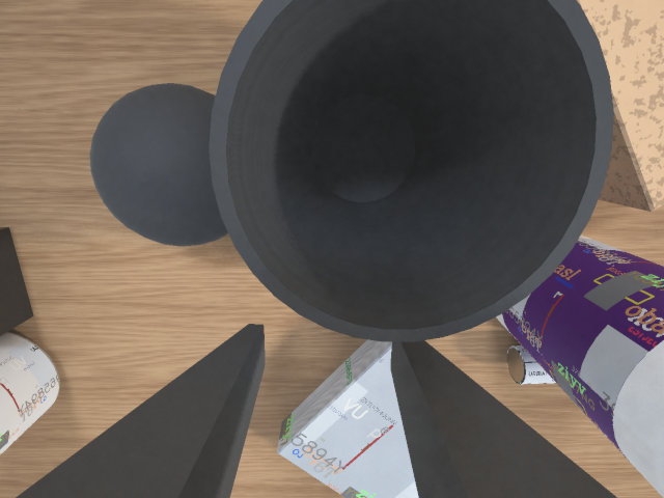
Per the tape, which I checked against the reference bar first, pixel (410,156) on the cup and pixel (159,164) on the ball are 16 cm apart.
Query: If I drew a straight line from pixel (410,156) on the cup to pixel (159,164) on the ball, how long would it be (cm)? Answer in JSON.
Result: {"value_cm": 16}
